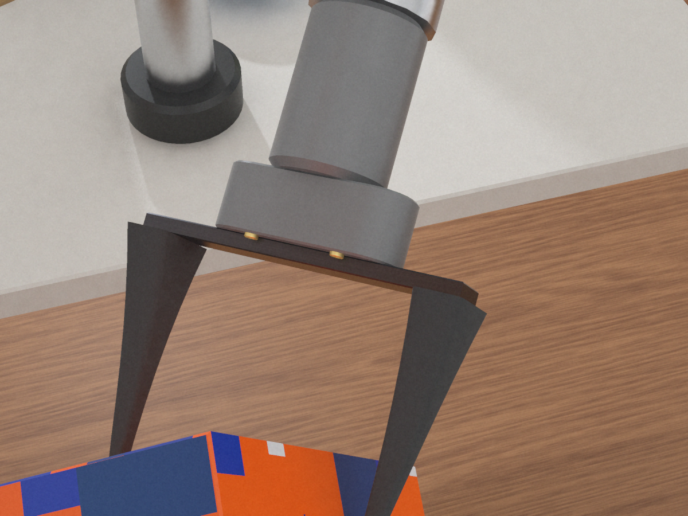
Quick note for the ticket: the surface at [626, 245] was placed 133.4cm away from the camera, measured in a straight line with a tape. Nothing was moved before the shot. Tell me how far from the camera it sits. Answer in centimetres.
133.4

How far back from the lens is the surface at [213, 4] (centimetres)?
75.4

